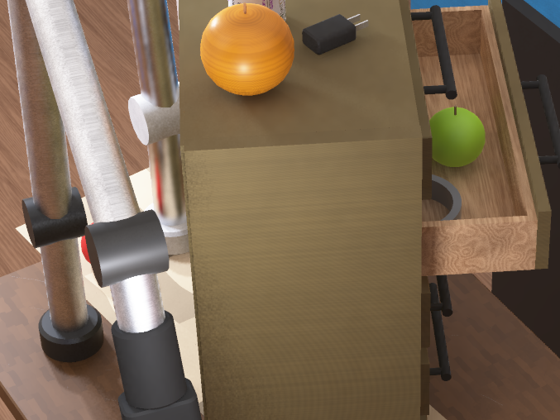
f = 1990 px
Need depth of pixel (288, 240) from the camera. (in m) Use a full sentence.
In camera coordinates, pixel (288, 240) has a depth of 1.79 m.
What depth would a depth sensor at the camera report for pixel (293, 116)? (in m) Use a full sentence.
Relative to the camera, pixel (293, 116) sits at a depth of 1.76 m.
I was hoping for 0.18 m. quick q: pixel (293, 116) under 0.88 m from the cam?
No.
